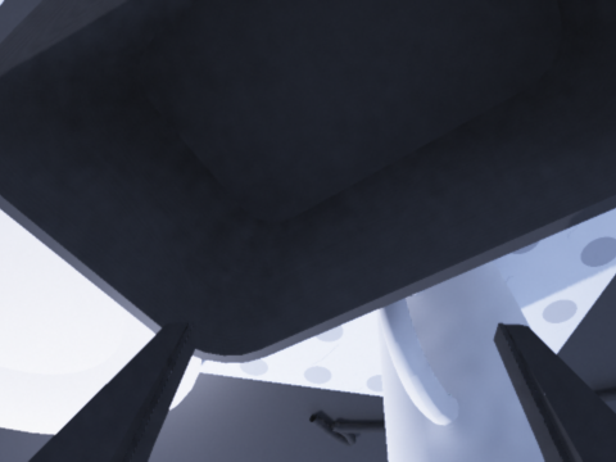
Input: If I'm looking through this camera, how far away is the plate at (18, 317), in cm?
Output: 23.9
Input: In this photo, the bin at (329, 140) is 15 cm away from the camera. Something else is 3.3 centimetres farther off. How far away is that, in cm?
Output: 18.3
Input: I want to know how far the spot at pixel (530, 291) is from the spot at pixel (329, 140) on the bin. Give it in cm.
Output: 13.2
